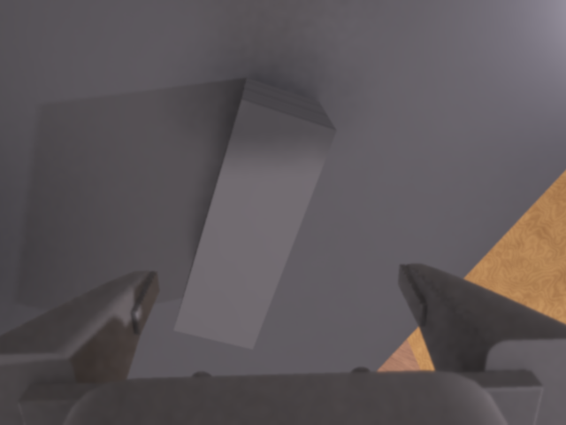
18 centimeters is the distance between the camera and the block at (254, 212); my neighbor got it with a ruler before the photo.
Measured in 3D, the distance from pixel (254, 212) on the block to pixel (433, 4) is 12 centimeters.
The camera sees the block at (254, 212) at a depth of 18 centimeters.
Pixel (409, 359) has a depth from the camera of 107 centimeters.
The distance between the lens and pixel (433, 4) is 20 centimeters.
